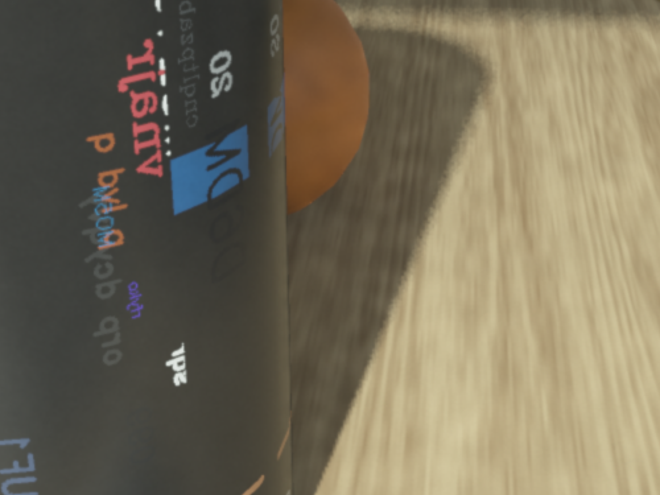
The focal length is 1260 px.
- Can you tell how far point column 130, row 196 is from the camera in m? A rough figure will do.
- Around 0.14 m
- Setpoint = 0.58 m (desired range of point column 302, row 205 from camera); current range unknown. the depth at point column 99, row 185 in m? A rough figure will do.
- Around 0.14 m
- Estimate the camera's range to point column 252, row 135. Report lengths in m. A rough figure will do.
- Around 0.15 m
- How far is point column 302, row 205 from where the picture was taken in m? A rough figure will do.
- Around 0.29 m
